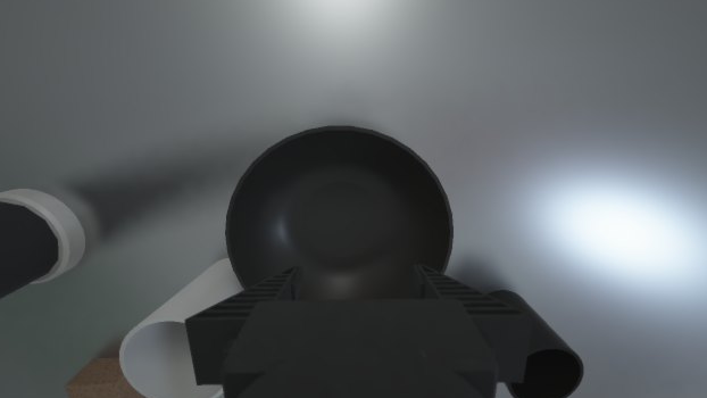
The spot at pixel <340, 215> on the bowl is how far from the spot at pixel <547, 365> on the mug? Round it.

It's about 25 cm.

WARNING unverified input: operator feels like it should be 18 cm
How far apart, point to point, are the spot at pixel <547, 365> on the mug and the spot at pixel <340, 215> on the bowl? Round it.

I'd say 25 cm.

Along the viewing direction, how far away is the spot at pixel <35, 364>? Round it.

About 33 cm.

